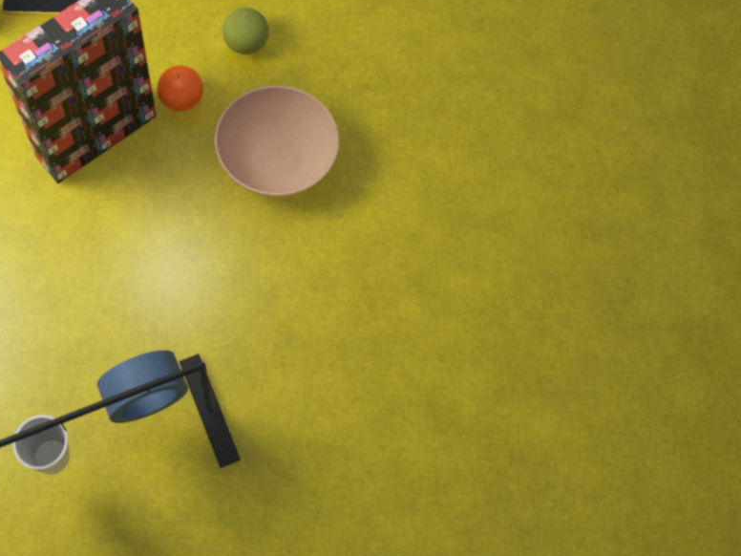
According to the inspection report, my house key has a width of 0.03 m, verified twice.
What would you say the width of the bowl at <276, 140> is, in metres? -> About 0.19 m.
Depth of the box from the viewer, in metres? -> About 1.51 m.
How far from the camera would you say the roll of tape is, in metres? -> About 1.35 m.
